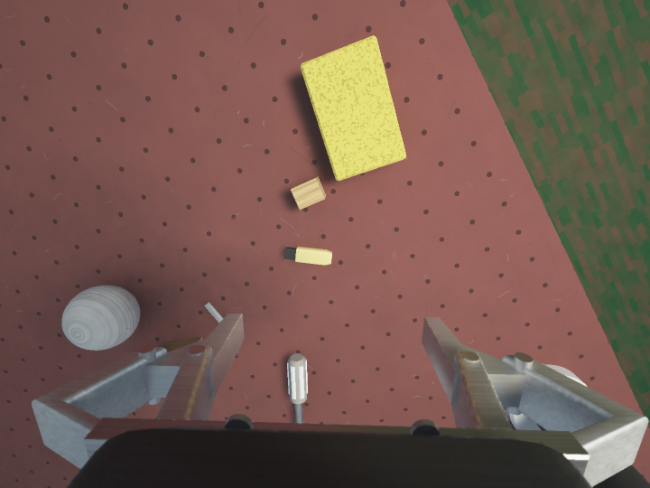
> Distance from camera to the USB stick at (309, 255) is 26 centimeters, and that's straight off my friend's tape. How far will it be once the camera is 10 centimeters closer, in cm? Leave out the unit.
16
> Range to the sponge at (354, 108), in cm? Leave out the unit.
21.3
